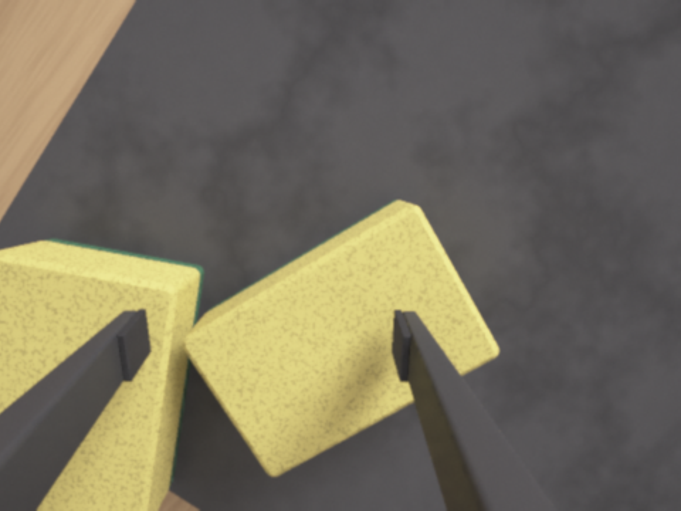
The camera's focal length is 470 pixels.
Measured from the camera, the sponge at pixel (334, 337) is 6.3 inches away.
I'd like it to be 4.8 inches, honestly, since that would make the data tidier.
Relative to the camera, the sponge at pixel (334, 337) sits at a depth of 6.3 inches.
